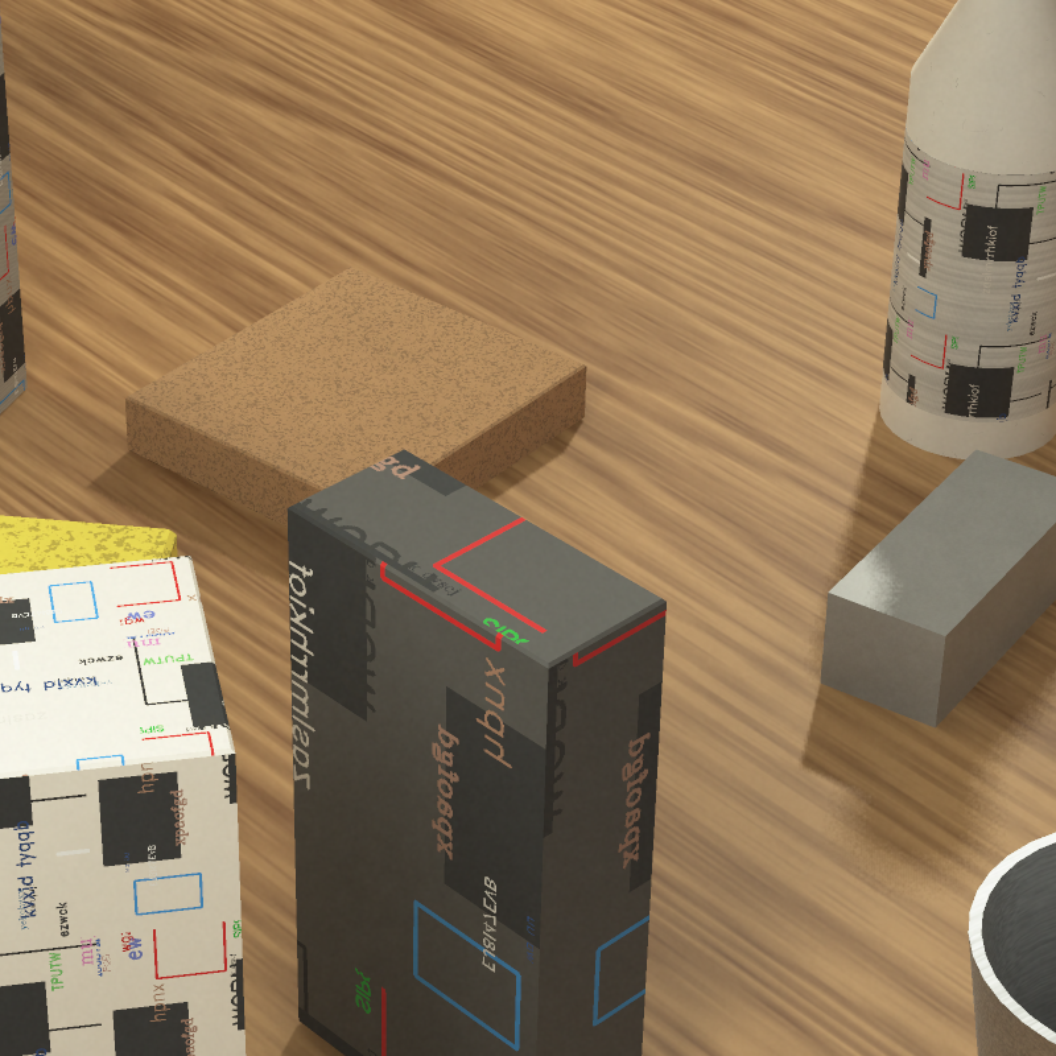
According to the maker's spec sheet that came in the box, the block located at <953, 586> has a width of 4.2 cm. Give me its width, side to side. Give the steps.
Real span = 4.2 cm (from the question)
No estimate is needed, so the answer is 4.2 cm.
